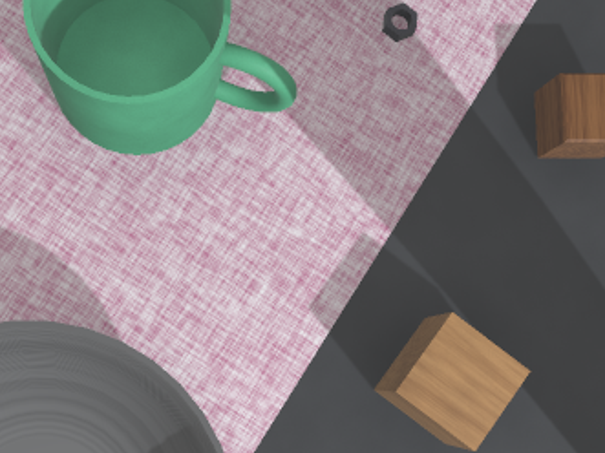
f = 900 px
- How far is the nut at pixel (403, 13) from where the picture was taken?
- 48.2 centimetres
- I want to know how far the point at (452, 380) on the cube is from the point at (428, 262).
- 7.6 centimetres
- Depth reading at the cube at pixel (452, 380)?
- 41.2 centimetres
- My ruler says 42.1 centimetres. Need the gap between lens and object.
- 42.1 centimetres
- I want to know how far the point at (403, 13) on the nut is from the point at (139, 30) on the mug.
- 14 centimetres
